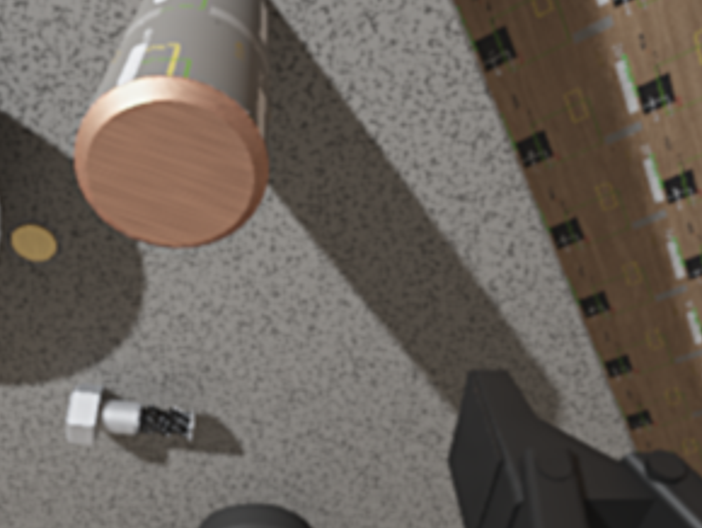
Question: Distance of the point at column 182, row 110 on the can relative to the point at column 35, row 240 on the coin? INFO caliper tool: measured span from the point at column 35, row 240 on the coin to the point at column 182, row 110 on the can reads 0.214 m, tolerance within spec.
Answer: Straight line: 0.214 m.

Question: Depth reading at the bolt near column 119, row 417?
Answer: The camera is 0.401 m from the bolt near column 119, row 417.

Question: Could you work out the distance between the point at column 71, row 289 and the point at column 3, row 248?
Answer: 0.042 m

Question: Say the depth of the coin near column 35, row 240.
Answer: It's 0.343 m away.

